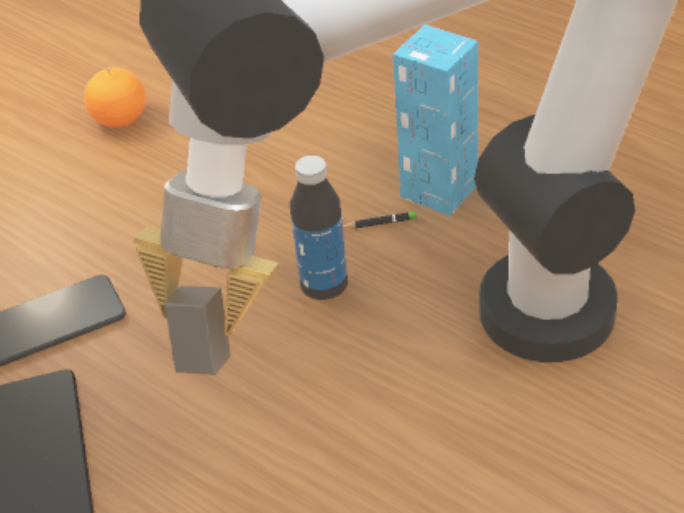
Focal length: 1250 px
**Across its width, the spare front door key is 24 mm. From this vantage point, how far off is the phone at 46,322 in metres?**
approximately 1.323m

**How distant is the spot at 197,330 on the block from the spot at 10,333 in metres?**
approximately 0.341m

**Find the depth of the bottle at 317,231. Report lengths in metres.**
approximately 1.261m

